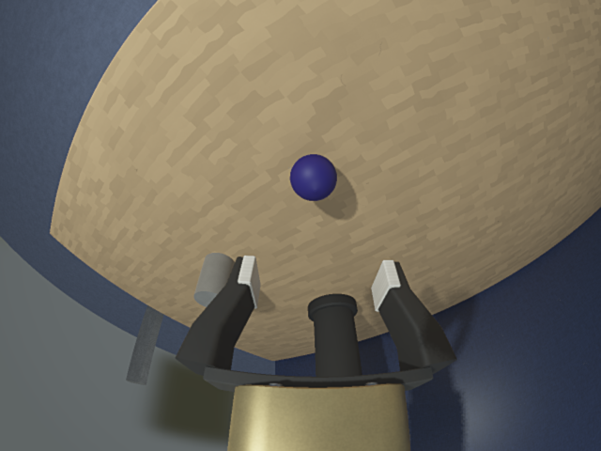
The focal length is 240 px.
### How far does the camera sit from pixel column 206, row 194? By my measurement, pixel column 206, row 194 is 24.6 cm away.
It's 24.6 cm away.

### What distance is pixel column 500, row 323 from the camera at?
Depth: 37.5 cm.

